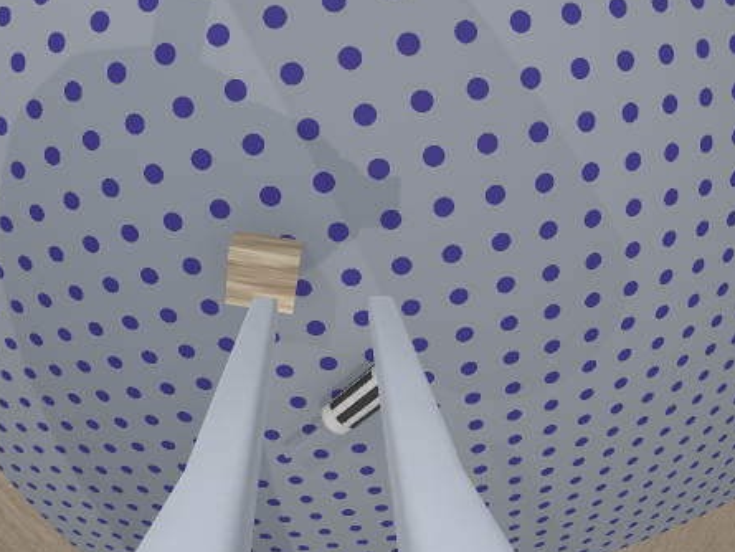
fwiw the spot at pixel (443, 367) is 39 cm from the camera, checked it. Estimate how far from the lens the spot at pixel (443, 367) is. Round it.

39 cm

